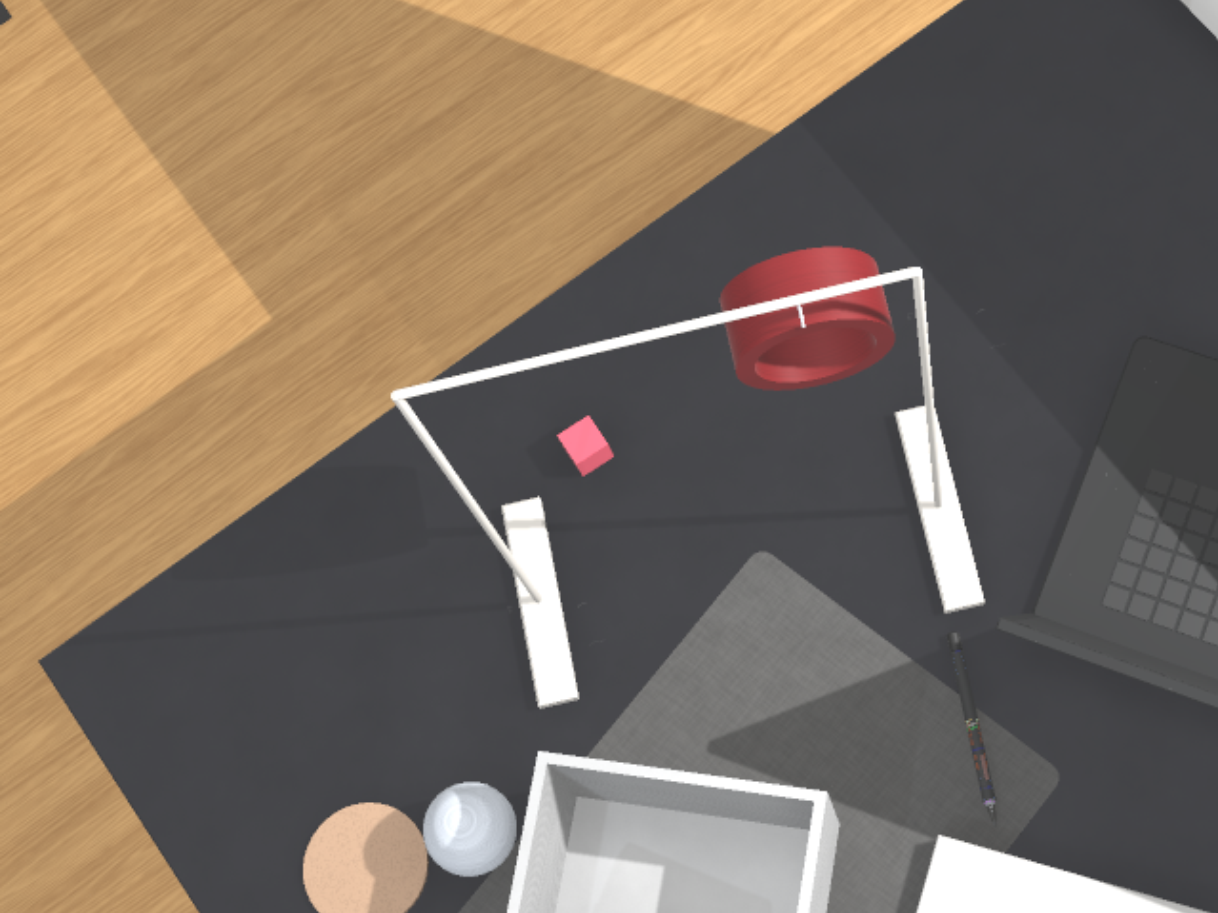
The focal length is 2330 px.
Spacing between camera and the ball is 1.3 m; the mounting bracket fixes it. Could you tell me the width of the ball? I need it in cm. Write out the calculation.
Depth ~ 130.0 cm (your figure)
Opposite edges: (424, 829), (515, 829)
Size in the image = 515 - 424 = 91 px
Physical size = depth * size in the image / focal length = 130.0 * 91 / 2330 = 5.1 cm
